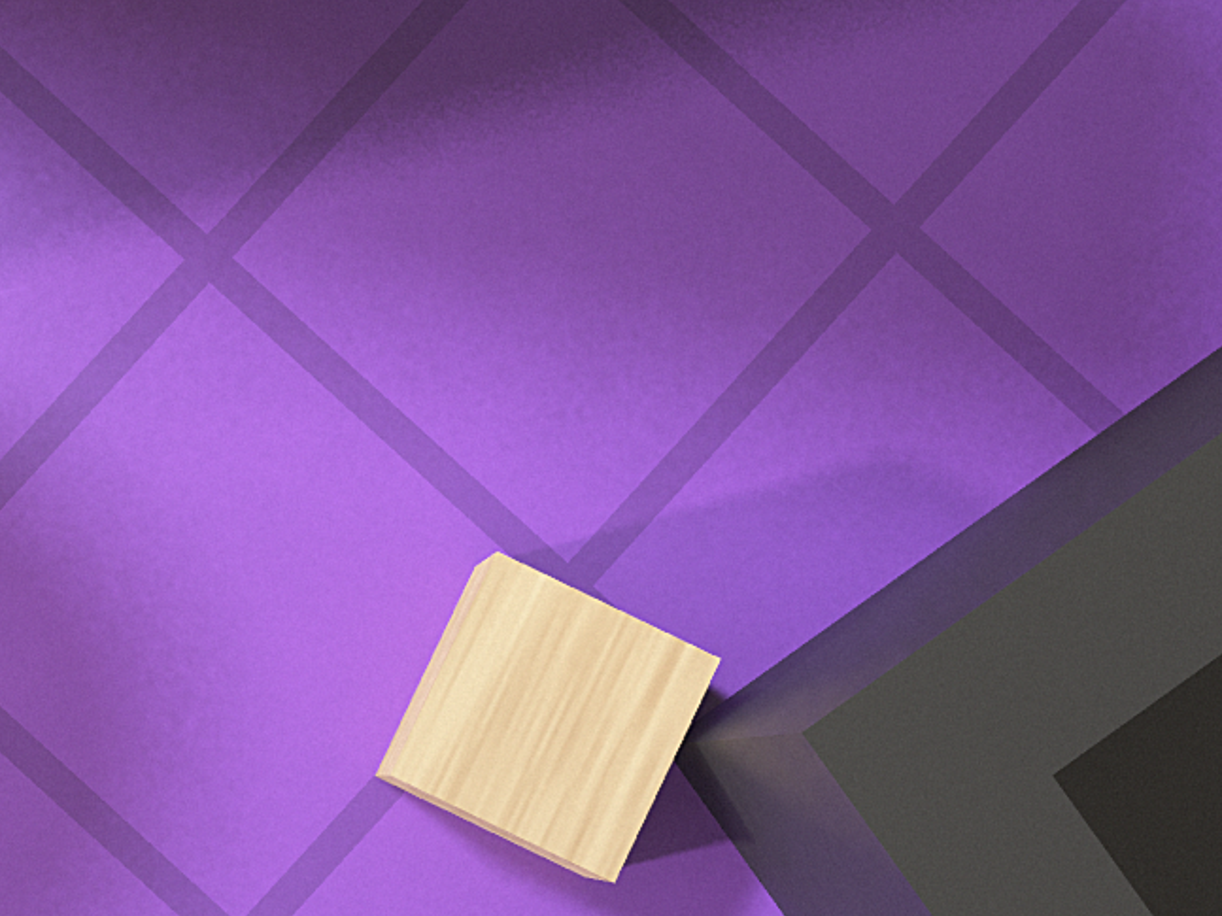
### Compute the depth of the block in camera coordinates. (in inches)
12.8 inches

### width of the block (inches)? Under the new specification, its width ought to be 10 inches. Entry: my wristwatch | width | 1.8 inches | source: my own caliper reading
0.9 inches

